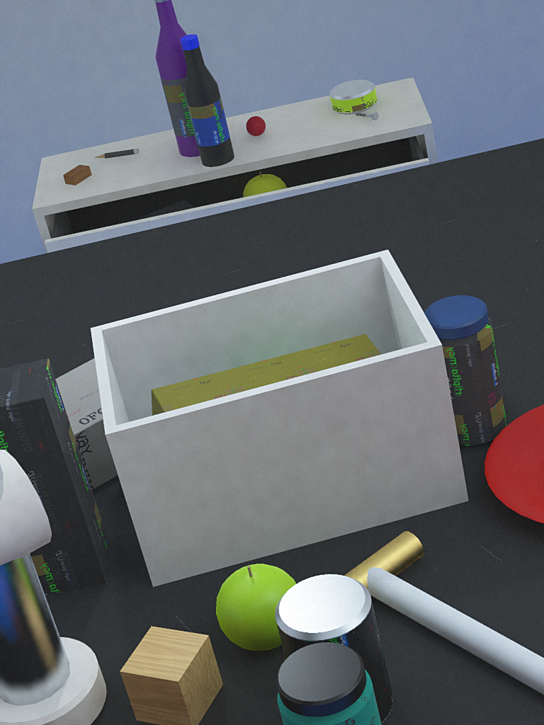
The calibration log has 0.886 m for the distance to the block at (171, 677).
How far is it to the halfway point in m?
0.443 m
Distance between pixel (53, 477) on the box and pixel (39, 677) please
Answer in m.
Roughly 0.145 m
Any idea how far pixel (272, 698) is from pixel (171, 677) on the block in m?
Roughly 0.067 m
